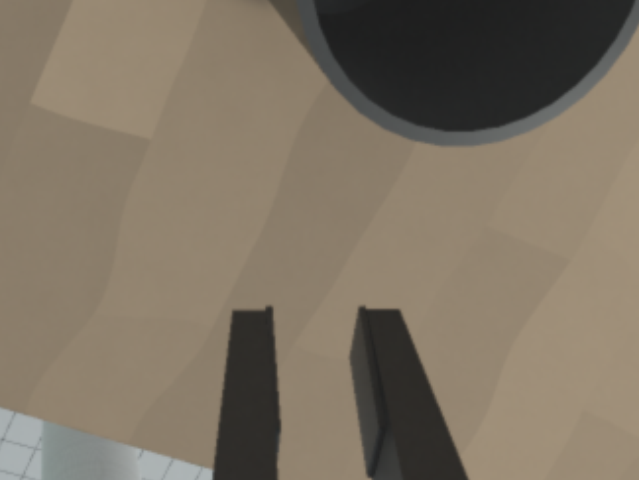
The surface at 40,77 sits 23cm from the camera.
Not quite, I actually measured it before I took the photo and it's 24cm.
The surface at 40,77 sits 24cm from the camera.
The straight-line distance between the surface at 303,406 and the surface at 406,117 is 16cm.
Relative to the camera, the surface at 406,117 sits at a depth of 17.6cm.
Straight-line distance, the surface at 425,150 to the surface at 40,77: 12.5cm.
